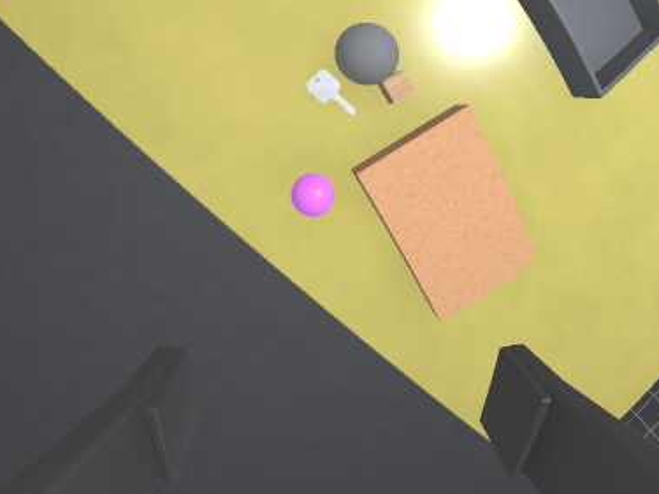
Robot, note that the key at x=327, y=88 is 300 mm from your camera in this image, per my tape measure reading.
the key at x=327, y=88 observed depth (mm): 300
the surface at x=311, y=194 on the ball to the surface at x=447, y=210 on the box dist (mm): 111
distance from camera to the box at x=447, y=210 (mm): 315
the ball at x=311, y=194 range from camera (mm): 296
